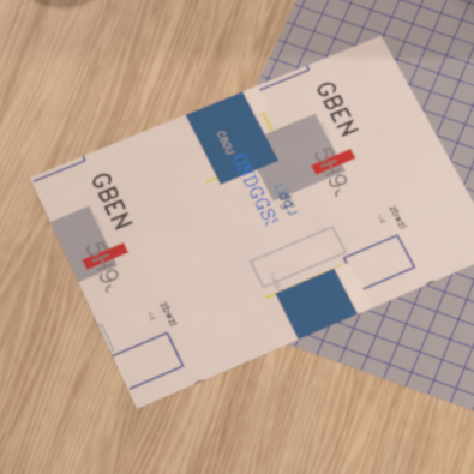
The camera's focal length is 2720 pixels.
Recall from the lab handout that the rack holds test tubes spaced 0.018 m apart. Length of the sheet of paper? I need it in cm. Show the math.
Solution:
Depth ≈ 206.2 cm
Edge pixels: (84, 292), (438, 140)
Size in pixels = √((438 − 84)² + (292 − 140)²) = 385 px
True size = depth × size in pixels / focal length = 206.2 × 385 / 2720 = 29.2 cm
